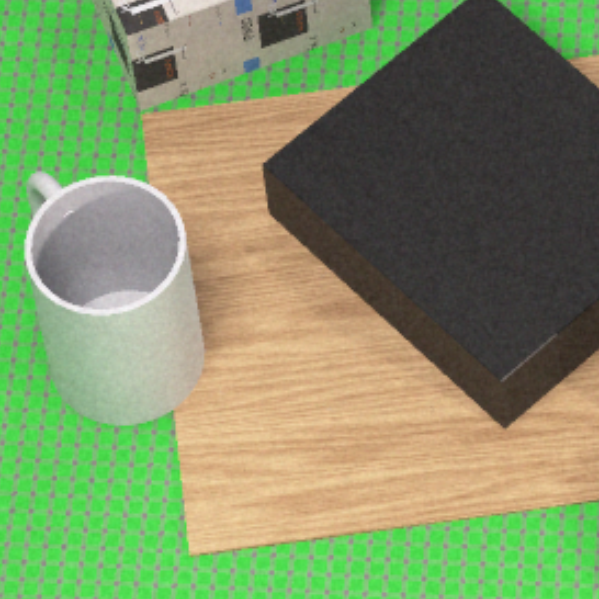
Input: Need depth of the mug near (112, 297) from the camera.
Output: 263 centimeters
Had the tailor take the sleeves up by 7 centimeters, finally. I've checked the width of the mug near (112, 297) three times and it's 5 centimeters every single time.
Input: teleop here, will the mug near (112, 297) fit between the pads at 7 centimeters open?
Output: Yes
